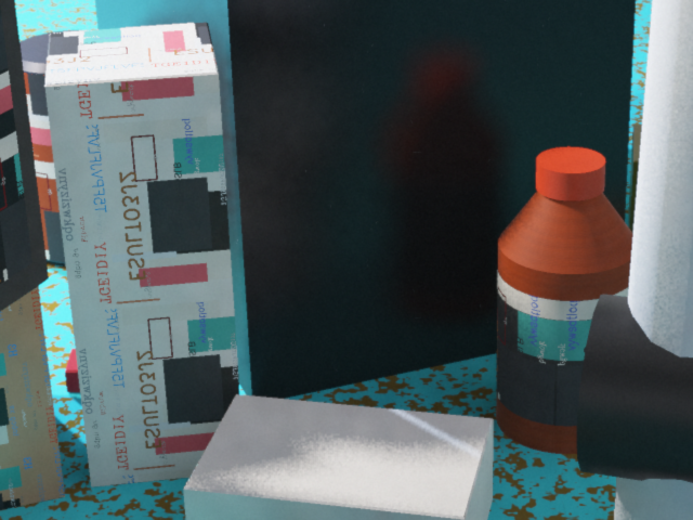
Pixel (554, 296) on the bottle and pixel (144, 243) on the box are 0.179 m apart.
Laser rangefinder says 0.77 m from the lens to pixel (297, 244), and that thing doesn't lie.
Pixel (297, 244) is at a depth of 0.77 m.
